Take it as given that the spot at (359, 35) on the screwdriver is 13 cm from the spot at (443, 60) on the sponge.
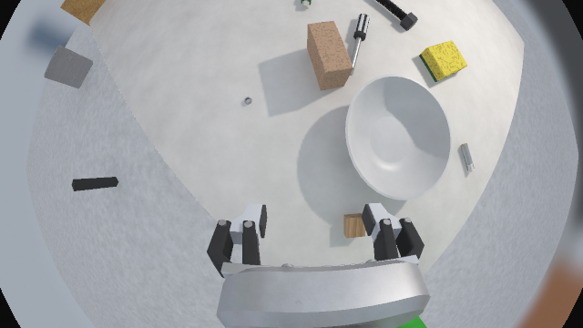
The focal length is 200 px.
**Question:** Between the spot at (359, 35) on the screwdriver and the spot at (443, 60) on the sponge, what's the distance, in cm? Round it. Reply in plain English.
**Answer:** From the spot at (359, 35) on the screwdriver to the spot at (443, 60) on the sponge it is 13 cm.

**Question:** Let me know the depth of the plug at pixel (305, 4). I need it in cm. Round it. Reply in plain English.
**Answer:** Along the camera's viewing axis, the plug at pixel (305, 4) is 22 cm out.

